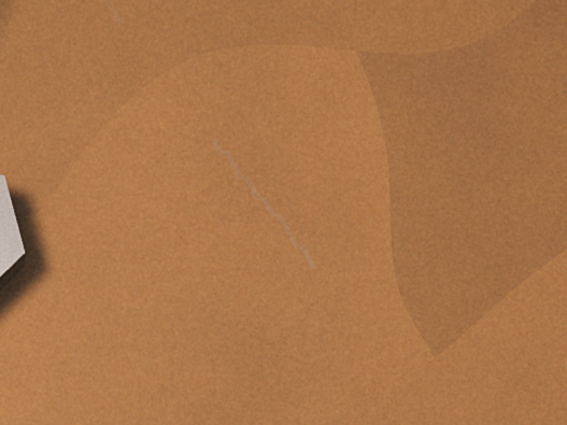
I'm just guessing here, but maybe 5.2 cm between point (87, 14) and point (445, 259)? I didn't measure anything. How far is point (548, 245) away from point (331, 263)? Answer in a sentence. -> From point (548, 245) to point (331, 263) it is 3 cm.
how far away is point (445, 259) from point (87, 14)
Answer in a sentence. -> Taking depth into account, point (87, 14) and point (445, 259) are 6.1 cm apart.
